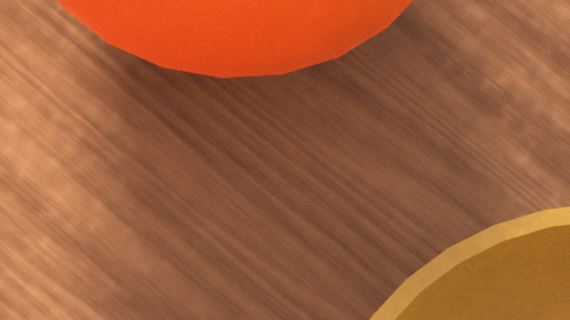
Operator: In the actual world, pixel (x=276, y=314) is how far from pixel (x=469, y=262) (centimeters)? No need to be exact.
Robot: Going straight from pixel (x=276, y=314) to pixel (x=469, y=262) covers 4 centimetres.
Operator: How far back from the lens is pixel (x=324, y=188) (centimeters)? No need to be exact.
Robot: The camera sees pixel (x=324, y=188) at a depth of 52 centimetres.
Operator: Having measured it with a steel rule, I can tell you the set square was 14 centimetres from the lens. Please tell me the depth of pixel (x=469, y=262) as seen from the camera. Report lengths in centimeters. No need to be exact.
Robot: Relative to the camera, pixel (x=469, y=262) sits at a depth of 48 centimetres.
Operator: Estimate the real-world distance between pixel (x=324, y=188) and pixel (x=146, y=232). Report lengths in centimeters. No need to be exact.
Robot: A straight line from pixel (x=324, y=188) to pixel (x=146, y=232) would be 3 centimetres long.
